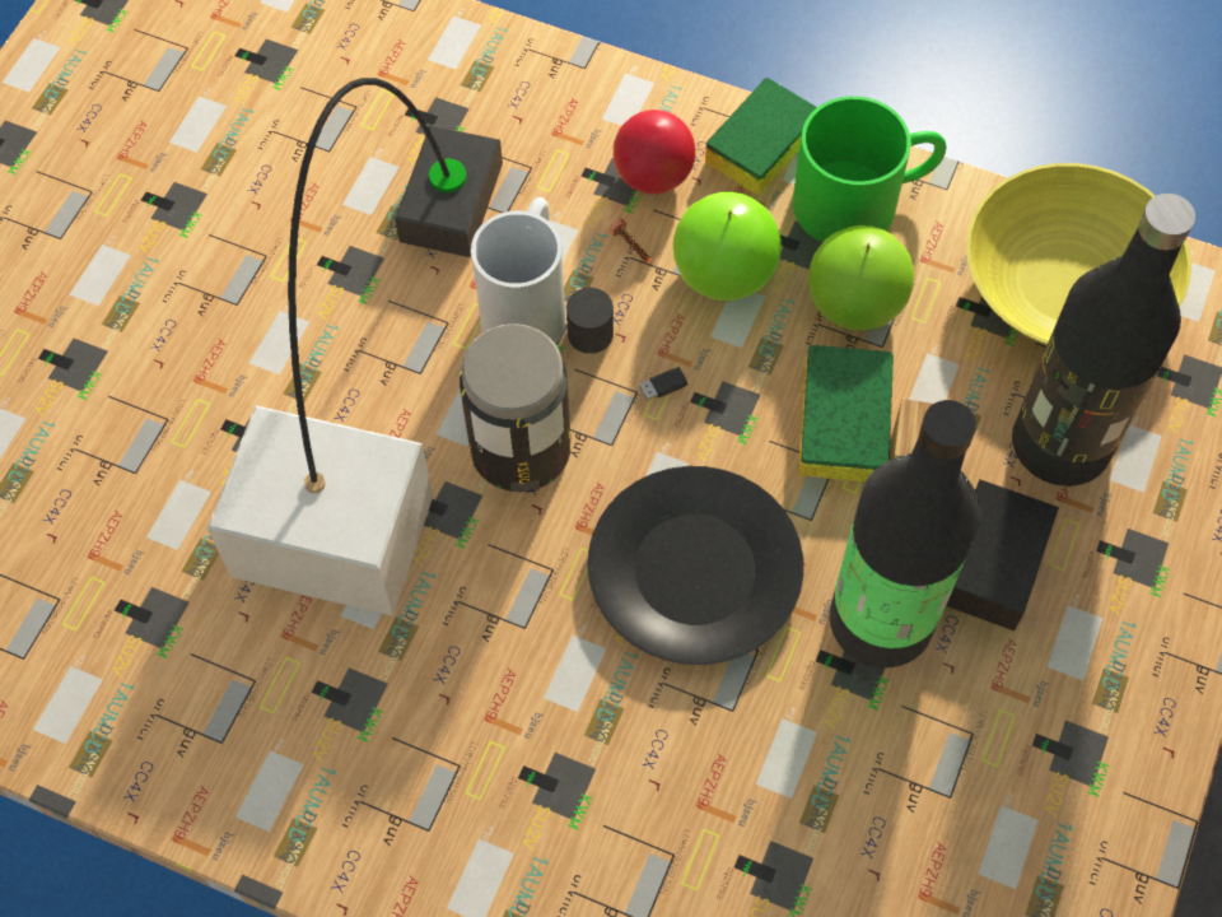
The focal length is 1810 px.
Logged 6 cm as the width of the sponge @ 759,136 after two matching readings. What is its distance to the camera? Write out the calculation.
Real span = 6.0 cm (given)
Endpoints: (734, 111), (789, 159)
Apparent span = √((789 - 734)² + (159 - 111)²) = 73 px
Distance = focal length × real span / apparent span = 1810 × 6.0 / 73 = 148.8 cm
